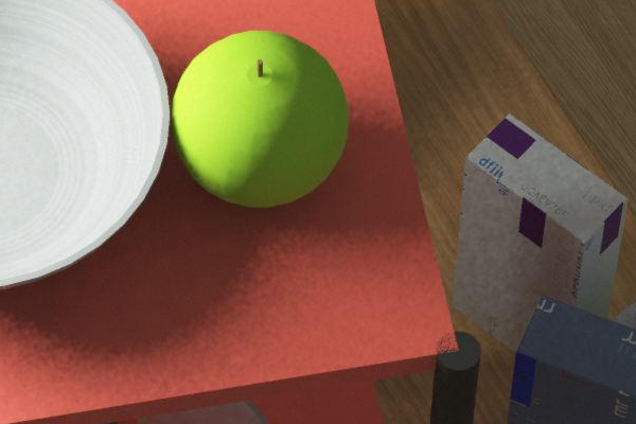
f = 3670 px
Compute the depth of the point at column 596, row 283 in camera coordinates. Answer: about 2.12 meters
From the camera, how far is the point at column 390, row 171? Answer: about 1.59 meters
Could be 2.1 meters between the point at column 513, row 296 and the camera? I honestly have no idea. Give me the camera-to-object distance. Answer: about 2.16 meters
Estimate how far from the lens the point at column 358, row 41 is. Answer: about 1.62 meters
